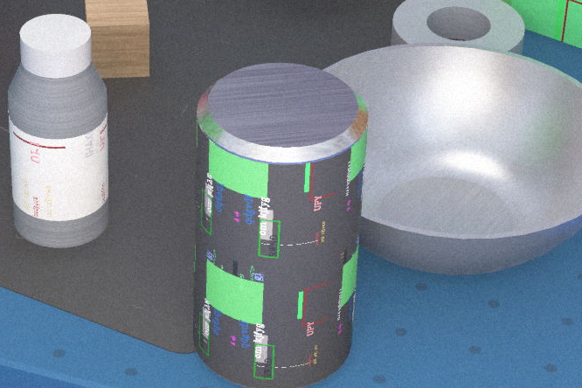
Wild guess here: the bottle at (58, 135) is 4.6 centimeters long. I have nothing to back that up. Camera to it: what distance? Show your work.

True span ~ 10.4 cm
Edge pixels: (54, 14), (63, 246)
Span in the image = sqrt((63 - 54)**2 + (246 - 14)**2) = 232 px
Focal length ~ 2130 px
Depth = focal length * true span / span in the image = 2130 * 10.4 / 232 = 95.5 cm
